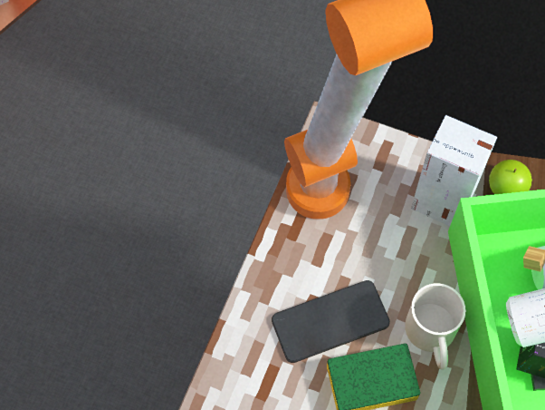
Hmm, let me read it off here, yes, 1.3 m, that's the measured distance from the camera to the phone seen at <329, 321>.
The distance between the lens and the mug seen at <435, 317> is 1.305 m.
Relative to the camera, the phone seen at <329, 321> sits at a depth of 1.3 m.
